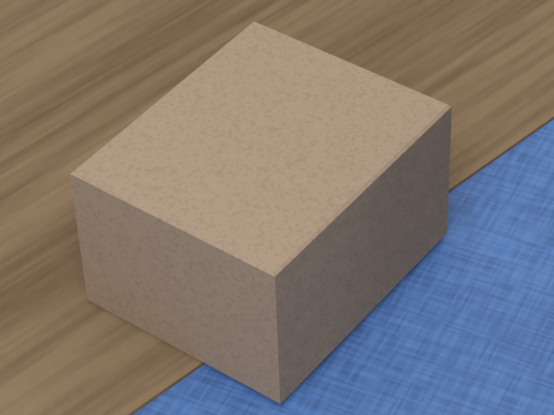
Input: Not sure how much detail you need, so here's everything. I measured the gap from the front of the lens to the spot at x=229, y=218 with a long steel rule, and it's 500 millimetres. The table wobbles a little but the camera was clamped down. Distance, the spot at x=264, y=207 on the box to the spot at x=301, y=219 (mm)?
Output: approximately 11mm
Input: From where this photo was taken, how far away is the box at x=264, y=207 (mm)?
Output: approximately 503mm
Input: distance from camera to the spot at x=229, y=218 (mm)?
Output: 500mm
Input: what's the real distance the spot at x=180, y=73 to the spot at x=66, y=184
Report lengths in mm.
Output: approximately 61mm
